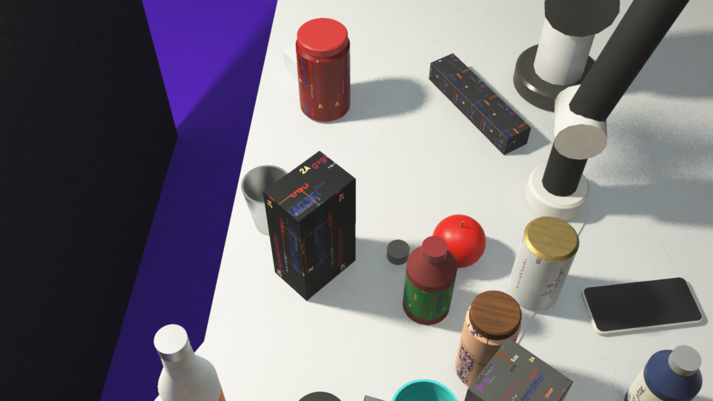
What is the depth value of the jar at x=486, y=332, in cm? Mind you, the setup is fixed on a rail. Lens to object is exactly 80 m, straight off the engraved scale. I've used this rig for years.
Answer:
About 80.4cm, going by the photo. Is 80 m a typo?
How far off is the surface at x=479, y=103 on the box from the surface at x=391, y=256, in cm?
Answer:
I'd say 30.4cm.
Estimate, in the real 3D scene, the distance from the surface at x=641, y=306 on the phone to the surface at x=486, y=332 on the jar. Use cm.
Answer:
approx 28.8cm
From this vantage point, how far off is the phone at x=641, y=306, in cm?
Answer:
It's 97.7cm away.
